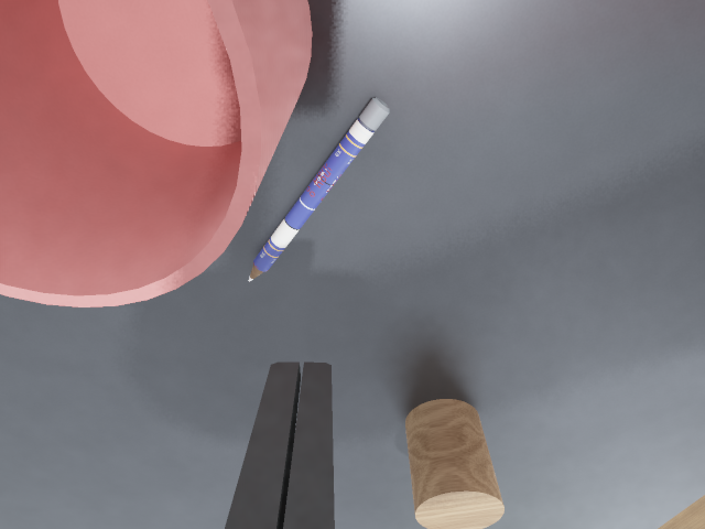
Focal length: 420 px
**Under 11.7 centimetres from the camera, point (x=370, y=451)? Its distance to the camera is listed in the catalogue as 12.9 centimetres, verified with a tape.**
no

